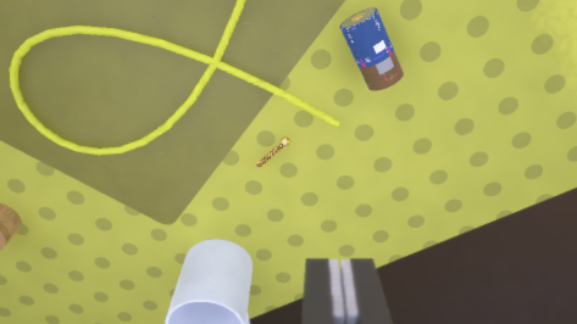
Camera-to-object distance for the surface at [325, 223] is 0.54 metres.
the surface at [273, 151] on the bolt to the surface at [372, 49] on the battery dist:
0.162 metres
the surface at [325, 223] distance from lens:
0.54 metres
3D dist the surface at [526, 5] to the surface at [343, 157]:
0.239 metres
